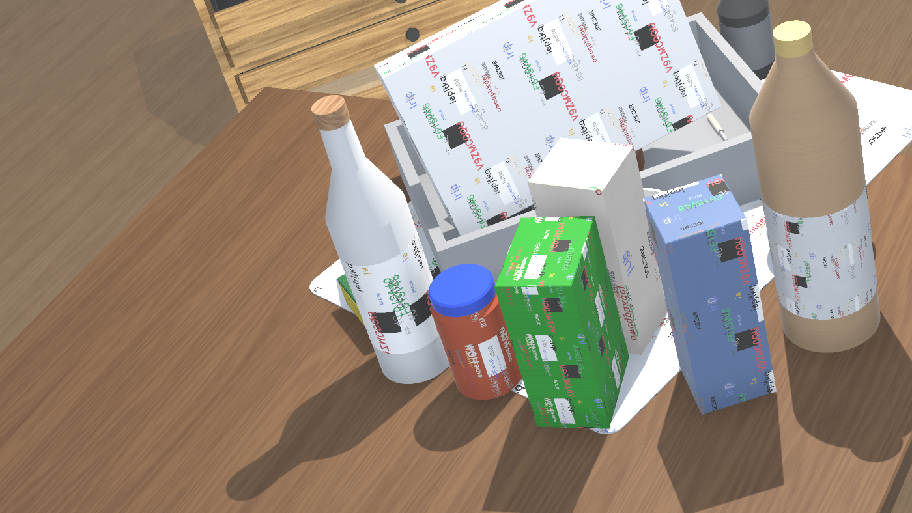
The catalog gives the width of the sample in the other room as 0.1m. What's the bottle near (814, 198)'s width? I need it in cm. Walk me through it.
Distance from the camera ≈ 129.6 cm
Opposite edges: (761, 192), (865, 180)
Span in pixels = √((865 − 761)² + (192 − 180)²) = 105 px
Focal length ≈ 1540 px
True span = distance from the camera × span in pixels ÷ focal length = 129.6 × 105 ÷ 1540 = 8.8 cm
